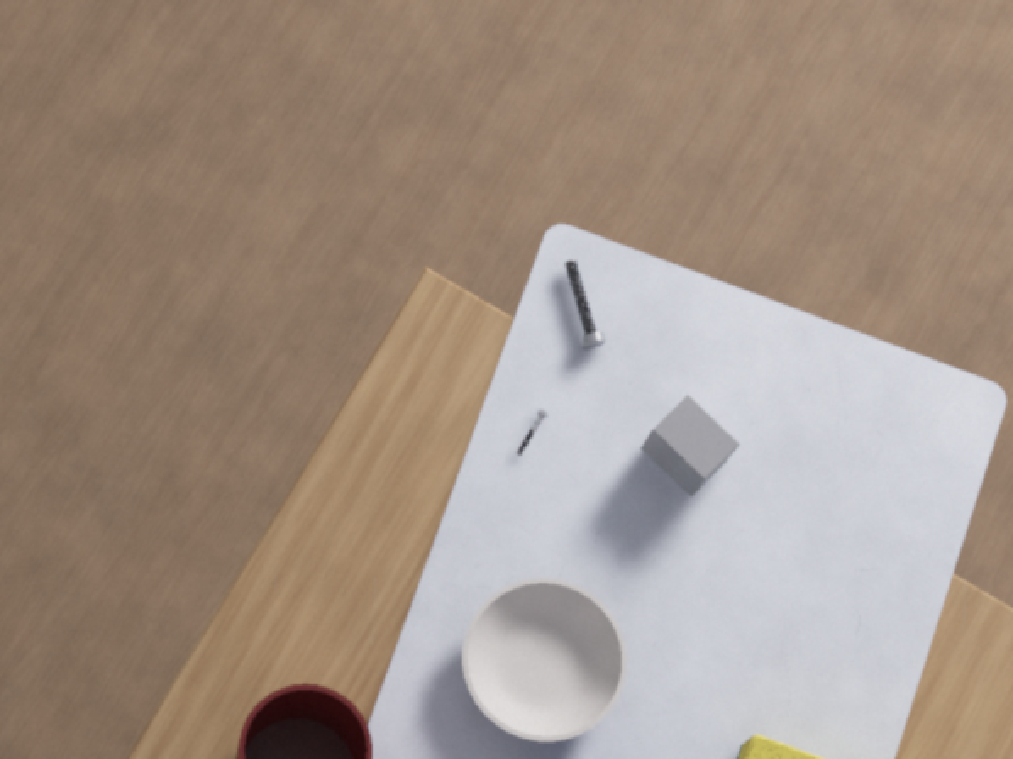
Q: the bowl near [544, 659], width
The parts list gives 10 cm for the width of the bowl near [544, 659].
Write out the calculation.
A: Actual size ≈ 10.0 cm (your figure)
Answer: 10.0 cm
